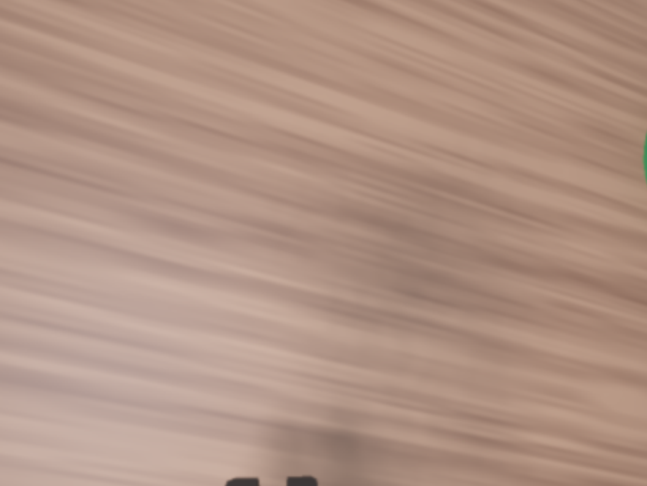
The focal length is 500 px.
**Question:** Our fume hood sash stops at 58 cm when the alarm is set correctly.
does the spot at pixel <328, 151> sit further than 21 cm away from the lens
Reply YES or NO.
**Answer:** NO.

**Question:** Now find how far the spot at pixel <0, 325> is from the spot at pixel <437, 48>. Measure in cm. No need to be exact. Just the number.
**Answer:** 17

